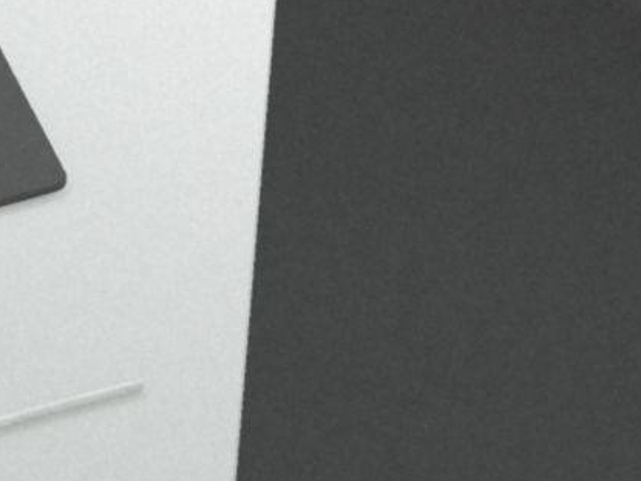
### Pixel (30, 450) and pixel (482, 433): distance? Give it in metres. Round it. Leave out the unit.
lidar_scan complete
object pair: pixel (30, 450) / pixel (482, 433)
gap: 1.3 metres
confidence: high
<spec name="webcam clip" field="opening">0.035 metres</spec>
1.3

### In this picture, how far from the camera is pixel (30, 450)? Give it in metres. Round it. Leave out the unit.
3

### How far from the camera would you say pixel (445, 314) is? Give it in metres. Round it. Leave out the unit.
4.4

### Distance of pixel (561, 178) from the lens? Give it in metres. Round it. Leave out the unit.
4.5

